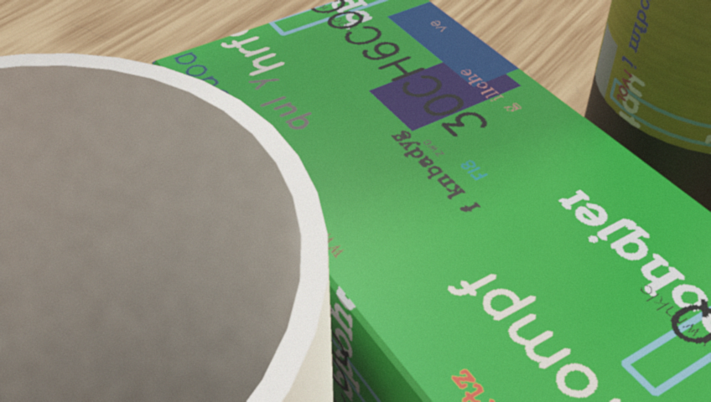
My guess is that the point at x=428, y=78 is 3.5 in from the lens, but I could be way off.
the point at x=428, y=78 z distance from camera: 6.9 in
